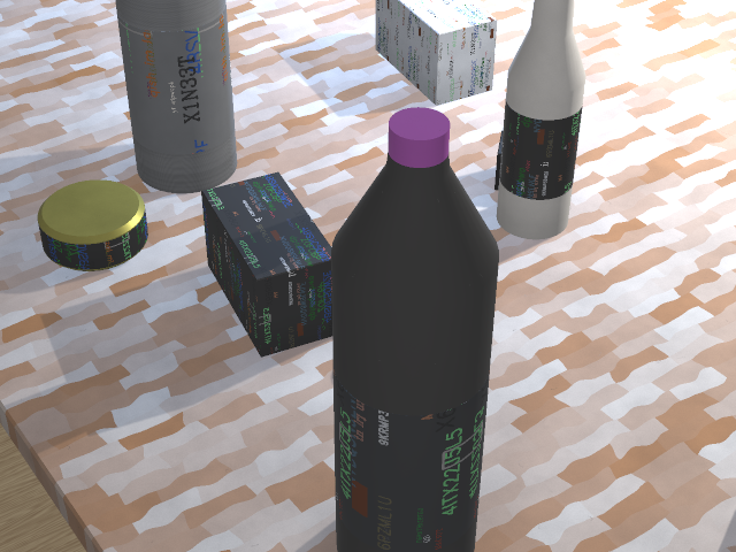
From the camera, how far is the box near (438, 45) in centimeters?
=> 120.2 cm.
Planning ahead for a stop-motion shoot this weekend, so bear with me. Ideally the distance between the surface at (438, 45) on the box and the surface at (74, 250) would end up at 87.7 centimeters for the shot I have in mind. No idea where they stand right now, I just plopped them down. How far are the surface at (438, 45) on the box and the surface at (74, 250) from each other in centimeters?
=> 39 cm.
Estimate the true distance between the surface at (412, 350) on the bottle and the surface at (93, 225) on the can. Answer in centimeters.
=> 43.8 cm.
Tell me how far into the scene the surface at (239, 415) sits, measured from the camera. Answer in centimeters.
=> 92.3 cm.
